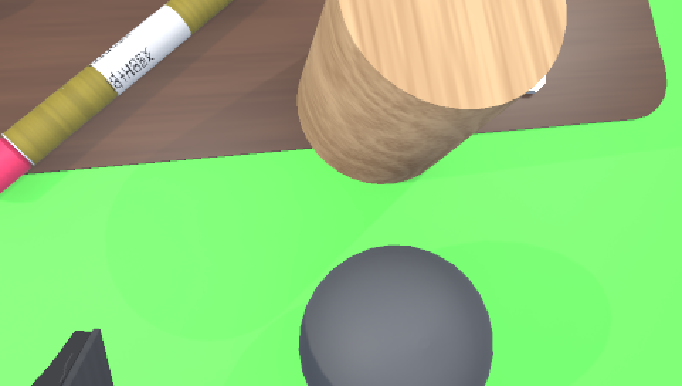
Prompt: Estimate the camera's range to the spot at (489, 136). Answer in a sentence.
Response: The z-distance from the camera to the spot at (489, 136) is 6.8 inches.

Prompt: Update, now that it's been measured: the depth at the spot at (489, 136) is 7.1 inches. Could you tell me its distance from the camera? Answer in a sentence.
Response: In camera coordinates, the spot at (489, 136) has a depth of 7.1 inches.

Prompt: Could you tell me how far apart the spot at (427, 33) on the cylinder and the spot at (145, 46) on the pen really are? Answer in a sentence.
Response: The distance from the spot at (427, 33) on the cylinder to the spot at (145, 46) on the pen is 3 inches.

